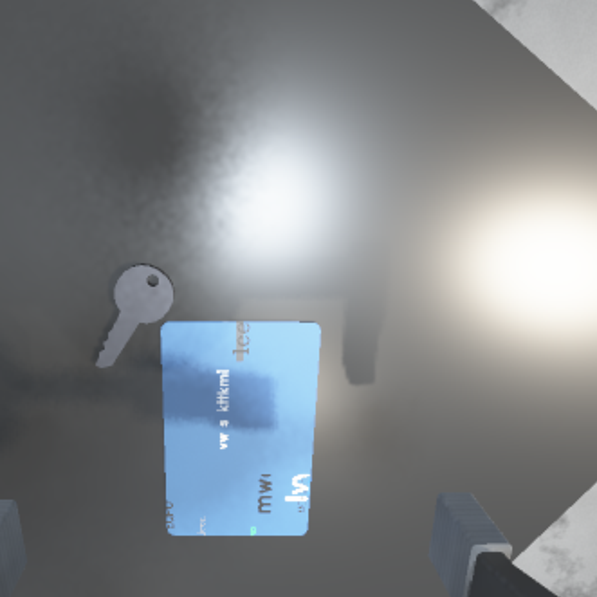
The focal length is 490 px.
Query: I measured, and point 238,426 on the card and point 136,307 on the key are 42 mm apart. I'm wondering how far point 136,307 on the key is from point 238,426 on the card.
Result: 42 mm.
